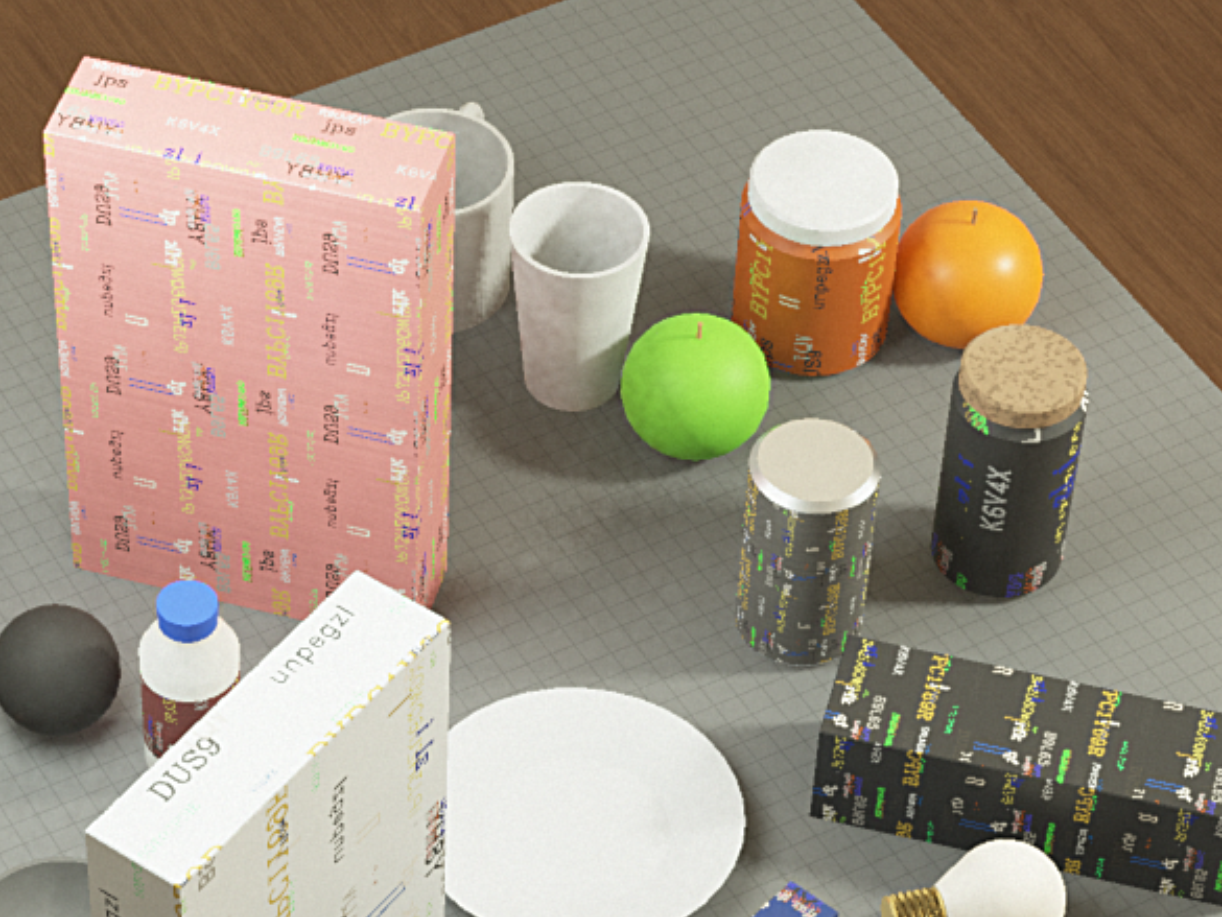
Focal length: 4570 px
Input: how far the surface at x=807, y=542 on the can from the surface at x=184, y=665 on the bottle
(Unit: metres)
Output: 0.32 meters
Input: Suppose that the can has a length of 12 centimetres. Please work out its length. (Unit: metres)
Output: 0.12 meters
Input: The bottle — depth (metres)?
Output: 2.04 meters
